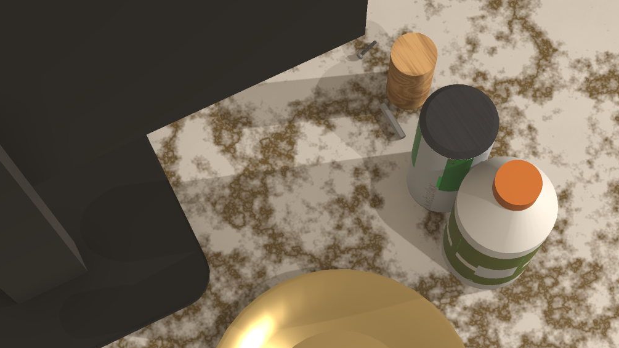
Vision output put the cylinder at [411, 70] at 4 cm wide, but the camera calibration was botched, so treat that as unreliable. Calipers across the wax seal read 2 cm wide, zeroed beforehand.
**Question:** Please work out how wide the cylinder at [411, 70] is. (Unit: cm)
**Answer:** About 3.3 cm.

